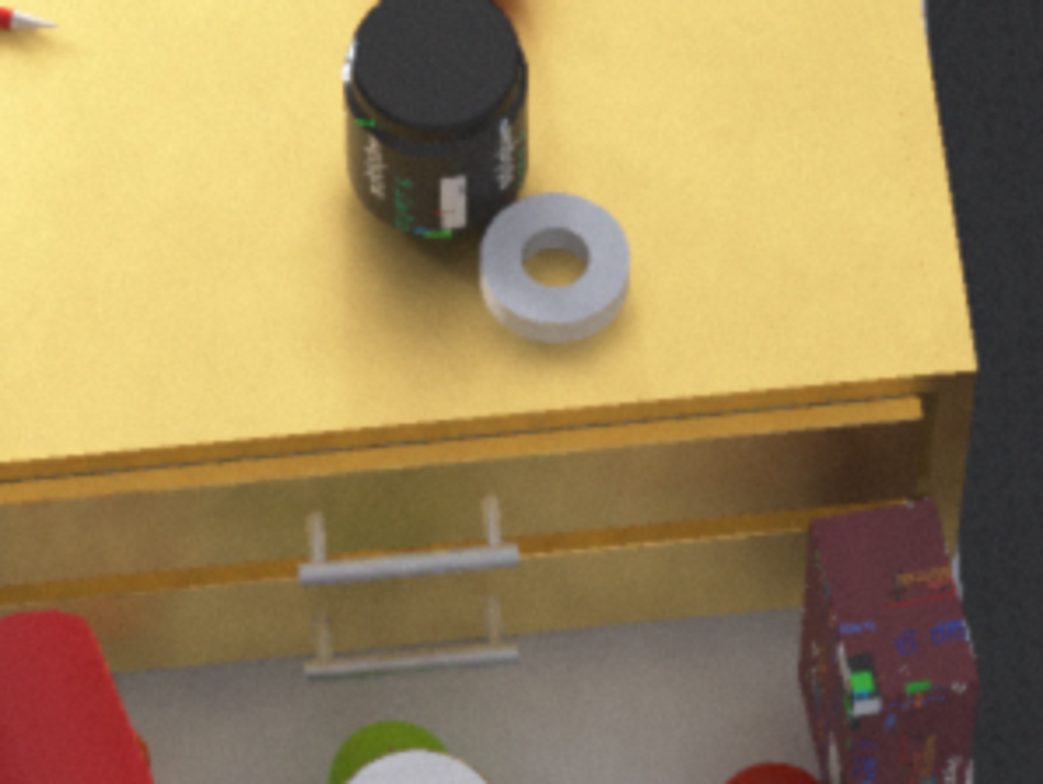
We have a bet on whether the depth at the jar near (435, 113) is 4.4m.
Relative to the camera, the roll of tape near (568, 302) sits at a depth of 3.32m.
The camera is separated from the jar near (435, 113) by 3.27m.
